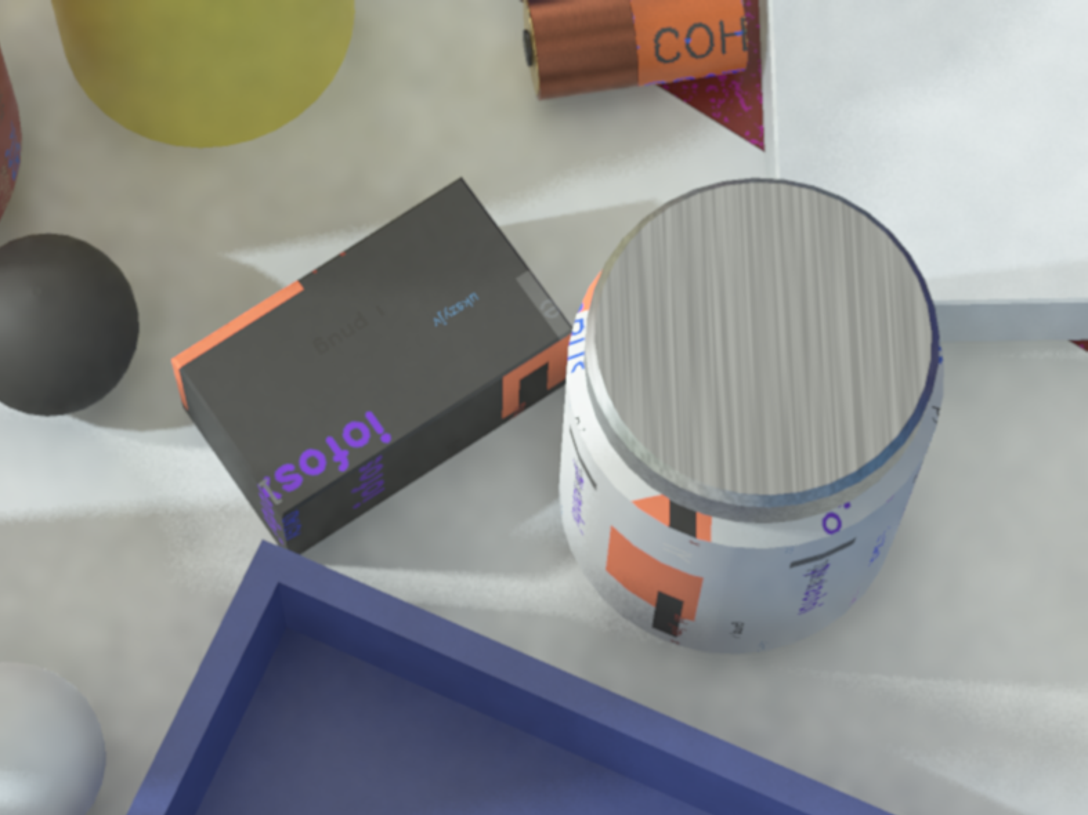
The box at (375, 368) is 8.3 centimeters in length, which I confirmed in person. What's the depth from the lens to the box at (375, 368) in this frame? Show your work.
Physical size ≈ 8.3 cm (your figure)
Edges: (223, 465), (528, 269)
Size in the image = √((528 - 223)² + (465 - 269)²) = 363 px
Focal length ≈ 3530 px
Depth = focal length × physical size / size in the image = 3530 × 8.3 / 363 = 80.7 cm
